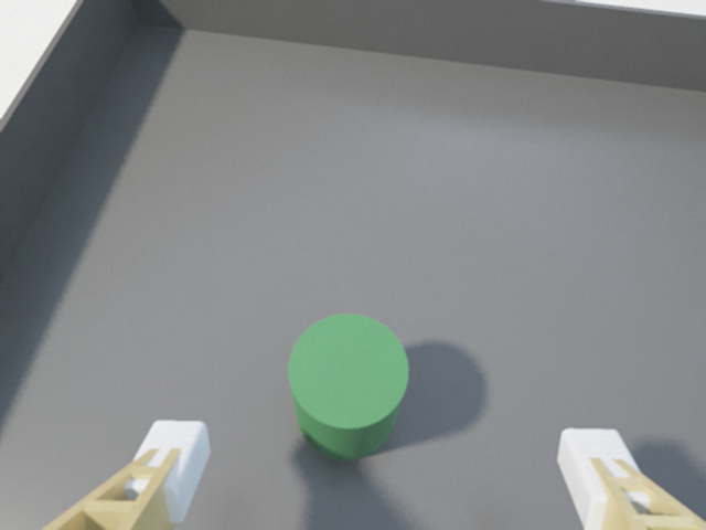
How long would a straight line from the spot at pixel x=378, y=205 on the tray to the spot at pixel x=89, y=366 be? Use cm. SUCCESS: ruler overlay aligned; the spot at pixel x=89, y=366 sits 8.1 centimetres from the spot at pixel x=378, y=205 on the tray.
8.1
